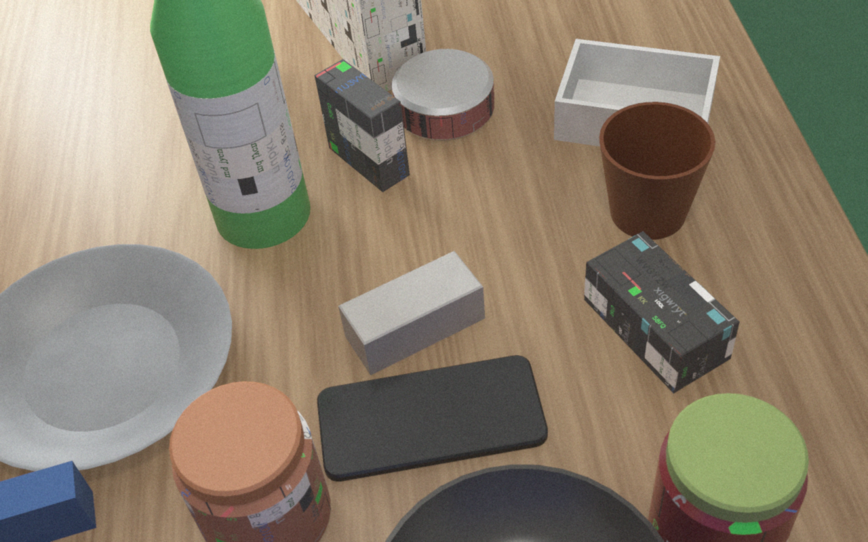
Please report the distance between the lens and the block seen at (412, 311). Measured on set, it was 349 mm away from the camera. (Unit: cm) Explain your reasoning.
Depth ≈ 34.9 cm (as stated)
So the depth is 34.9 cm.
